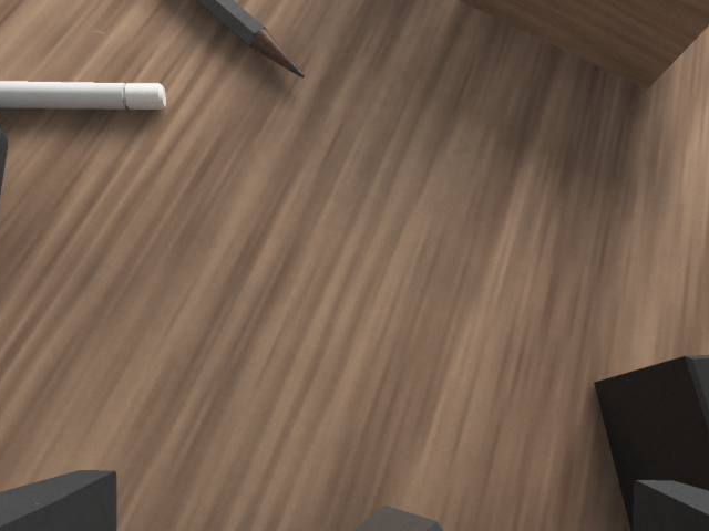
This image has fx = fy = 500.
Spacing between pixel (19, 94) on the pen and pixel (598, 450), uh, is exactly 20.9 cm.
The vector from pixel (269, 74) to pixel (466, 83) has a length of 7.6 cm.
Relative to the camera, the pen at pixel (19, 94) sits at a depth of 15.9 cm.
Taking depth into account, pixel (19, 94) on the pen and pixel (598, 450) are 20.9 cm apart.
